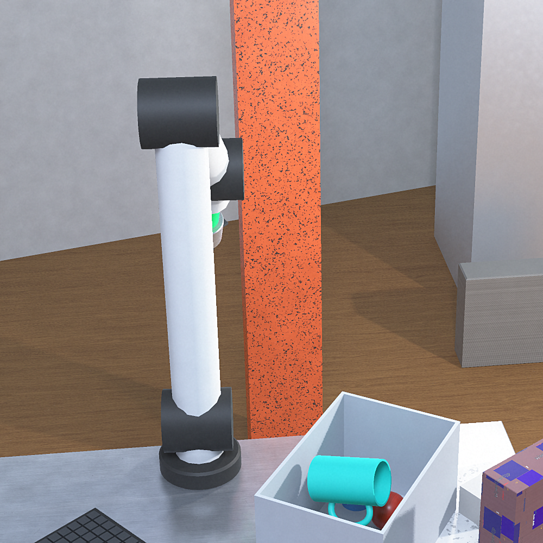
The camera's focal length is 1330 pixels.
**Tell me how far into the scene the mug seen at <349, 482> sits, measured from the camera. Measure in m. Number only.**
1.94

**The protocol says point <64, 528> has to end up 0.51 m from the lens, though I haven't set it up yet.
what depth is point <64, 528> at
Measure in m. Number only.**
2.08

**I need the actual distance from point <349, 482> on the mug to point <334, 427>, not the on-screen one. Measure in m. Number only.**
0.19

